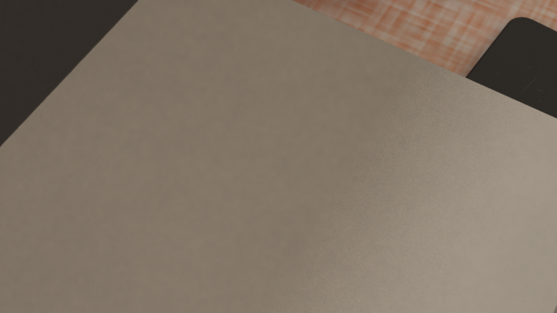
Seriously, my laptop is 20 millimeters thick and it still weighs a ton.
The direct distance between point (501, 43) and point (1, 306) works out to 302 millimeters.
